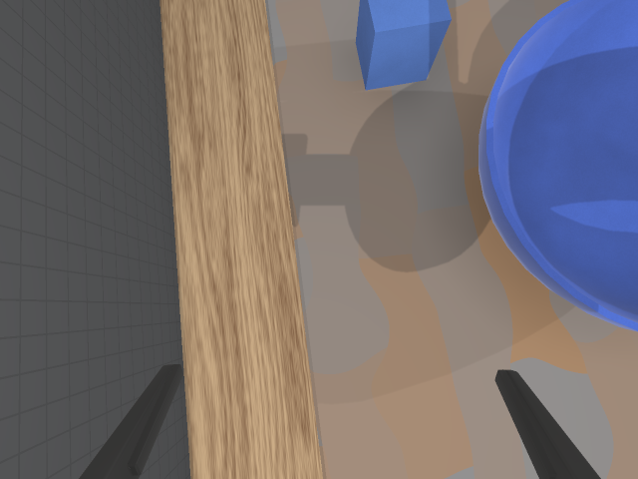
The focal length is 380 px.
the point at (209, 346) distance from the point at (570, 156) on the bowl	834 mm
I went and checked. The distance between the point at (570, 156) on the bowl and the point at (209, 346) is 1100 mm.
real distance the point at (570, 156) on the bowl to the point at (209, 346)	1100 mm
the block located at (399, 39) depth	261 mm
